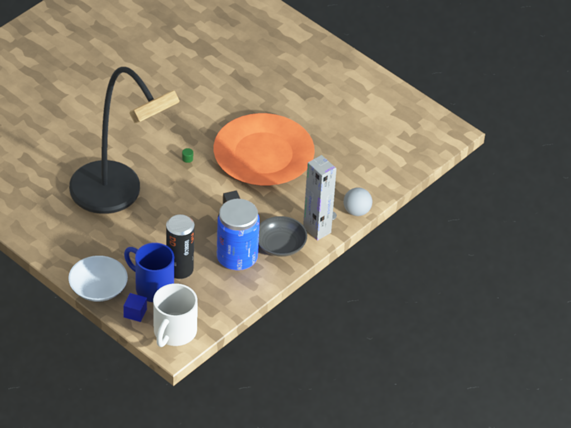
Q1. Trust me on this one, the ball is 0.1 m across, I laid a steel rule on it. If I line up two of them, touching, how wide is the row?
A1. 0.2 m

